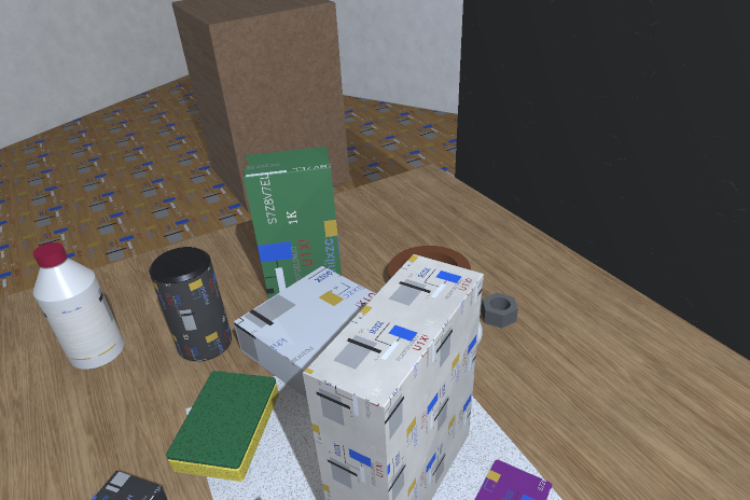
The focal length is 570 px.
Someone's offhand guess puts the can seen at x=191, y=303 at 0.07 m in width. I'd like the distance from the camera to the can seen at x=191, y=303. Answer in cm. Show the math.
Real span ≈ 6.3 cm
Endpoints: (163, 313), (220, 294)
Span in the image = √((220 − 163)² + (313 − 294)²) = 60 px
Depth = focal length × real span / span in the image = 570 × 6.3 / 60 = 59.9 cm
